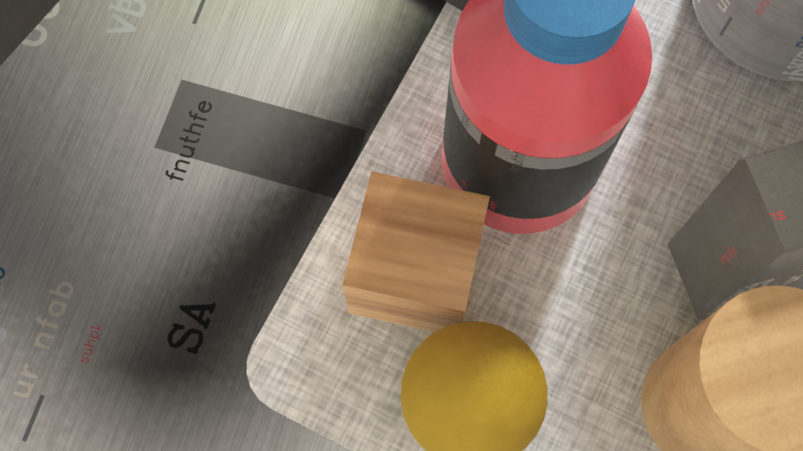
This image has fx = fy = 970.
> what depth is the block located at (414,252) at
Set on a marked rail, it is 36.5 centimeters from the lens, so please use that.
36.5 centimeters.
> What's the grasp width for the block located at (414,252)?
4.7 centimeters.
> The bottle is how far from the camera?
30.9 centimeters.
